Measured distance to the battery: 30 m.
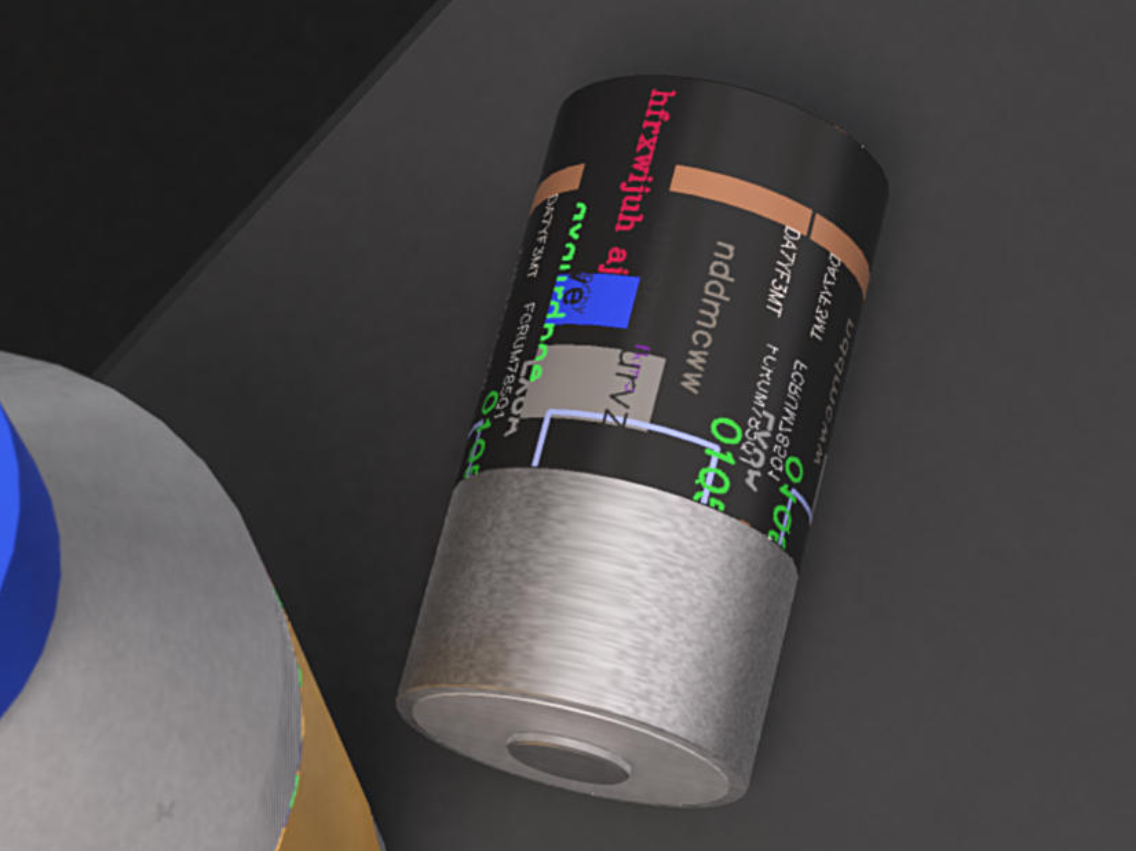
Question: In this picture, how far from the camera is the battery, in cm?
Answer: 30 m can't be right. It looks like about 30 cm.

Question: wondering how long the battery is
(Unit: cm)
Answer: approx. 6.7 cm

